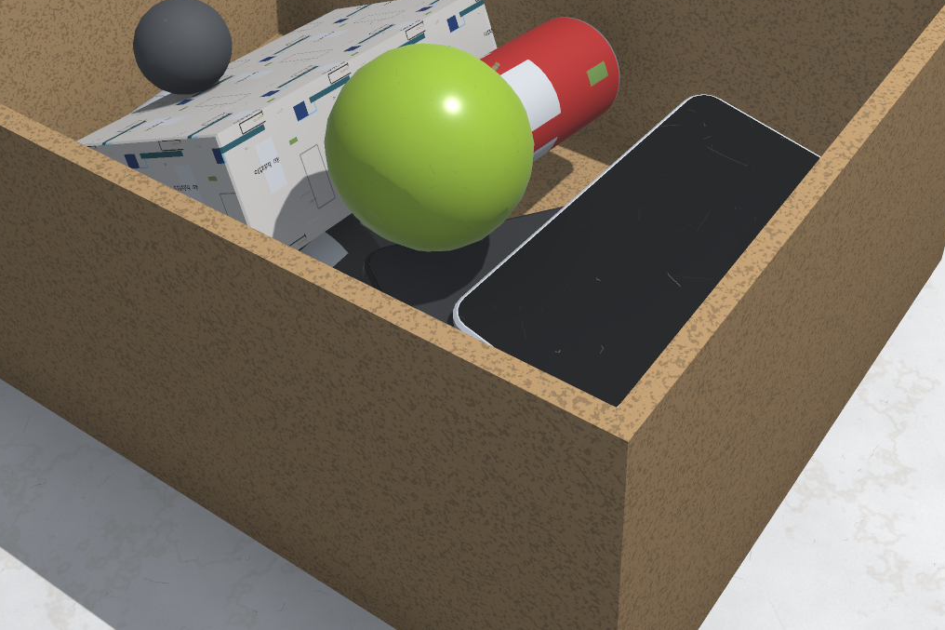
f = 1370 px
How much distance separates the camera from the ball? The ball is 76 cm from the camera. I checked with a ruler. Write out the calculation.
Distance from the camera = 76.0 cm, as given
So the depth is 76.0 cm.
